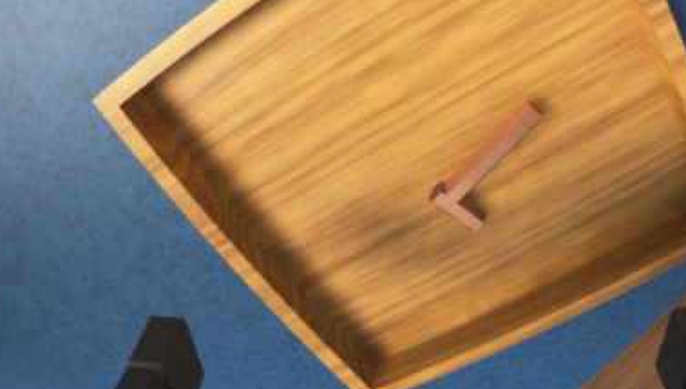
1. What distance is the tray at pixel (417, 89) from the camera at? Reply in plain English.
Depth: 6.1in.
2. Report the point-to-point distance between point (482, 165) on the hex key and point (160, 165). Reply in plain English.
Close to 3.5in.
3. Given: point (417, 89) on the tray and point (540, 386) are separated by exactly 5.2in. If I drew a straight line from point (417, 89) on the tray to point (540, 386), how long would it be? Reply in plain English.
5.2in
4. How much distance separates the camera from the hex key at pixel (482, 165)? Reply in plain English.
Depth: 6.2in.
